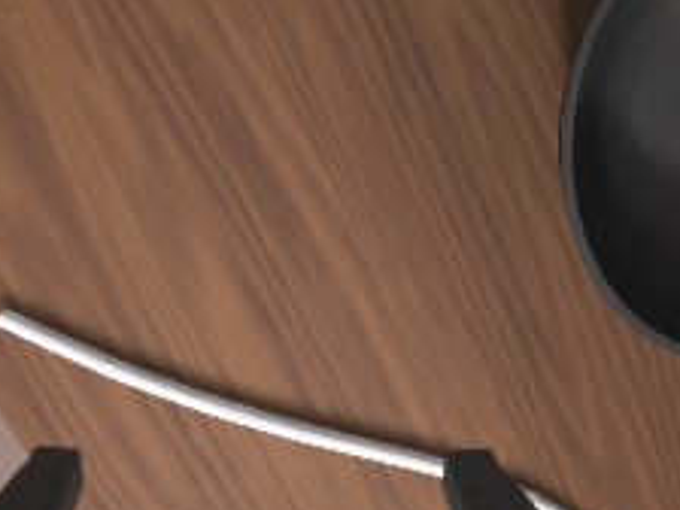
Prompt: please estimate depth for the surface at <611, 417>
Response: 27.2cm.

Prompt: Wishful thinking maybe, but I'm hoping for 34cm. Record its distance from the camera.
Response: 27.2cm.

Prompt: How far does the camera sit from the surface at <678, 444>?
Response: 27.9cm.

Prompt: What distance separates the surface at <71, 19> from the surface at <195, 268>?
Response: 8.4cm.

